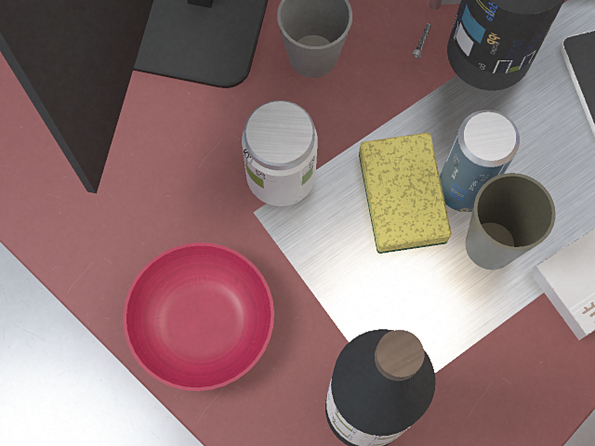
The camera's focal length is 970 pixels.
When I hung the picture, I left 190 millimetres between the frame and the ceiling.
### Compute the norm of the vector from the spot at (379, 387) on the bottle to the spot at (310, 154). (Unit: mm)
274

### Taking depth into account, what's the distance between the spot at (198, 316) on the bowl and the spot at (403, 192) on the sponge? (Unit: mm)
228

